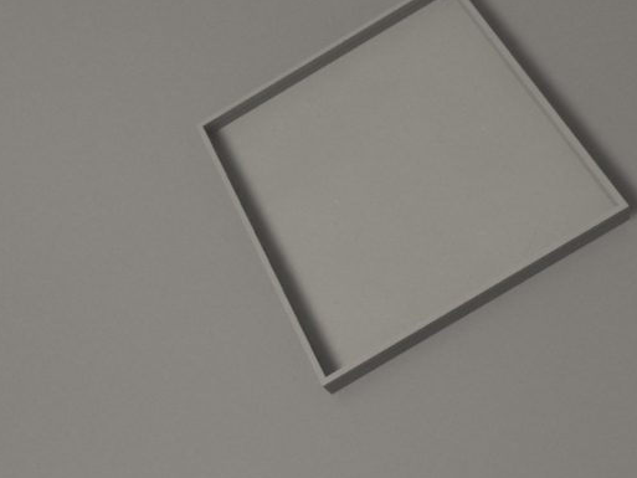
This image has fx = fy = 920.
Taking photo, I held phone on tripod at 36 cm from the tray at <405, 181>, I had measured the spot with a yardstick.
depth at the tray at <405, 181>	36 cm.
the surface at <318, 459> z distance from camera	32.6 cm.
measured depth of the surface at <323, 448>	32.7 cm.
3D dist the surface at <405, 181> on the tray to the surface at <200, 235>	8.9 cm.
